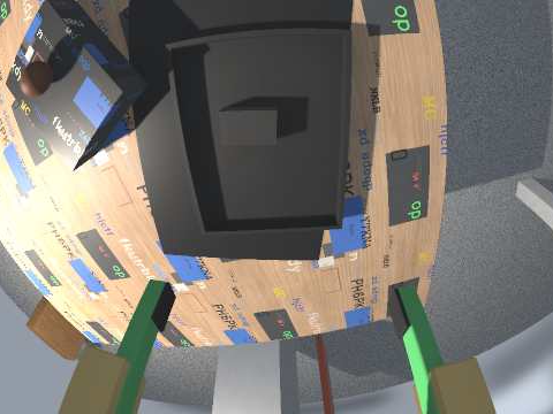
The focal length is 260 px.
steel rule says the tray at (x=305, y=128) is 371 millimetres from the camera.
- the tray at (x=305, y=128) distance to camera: 371 millimetres
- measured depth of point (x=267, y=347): 1754 millimetres
